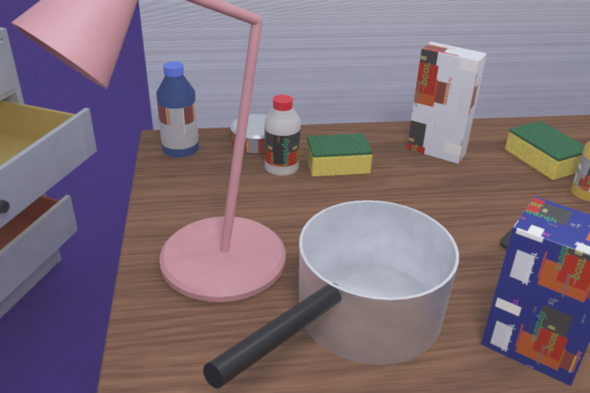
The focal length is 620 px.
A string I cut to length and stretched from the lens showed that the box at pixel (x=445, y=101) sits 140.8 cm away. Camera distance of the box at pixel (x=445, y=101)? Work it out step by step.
Depth ≈ 140.8 cm, as given
There's nothing to calculate: the depth is 140.8 cm.
